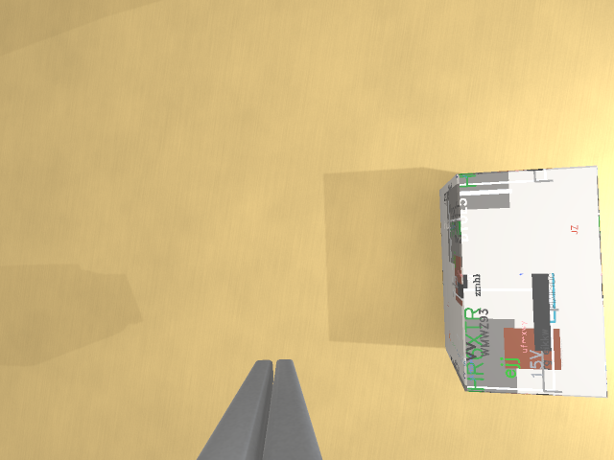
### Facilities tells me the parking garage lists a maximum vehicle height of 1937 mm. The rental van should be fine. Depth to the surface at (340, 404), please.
247 mm

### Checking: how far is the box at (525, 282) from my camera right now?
165 mm

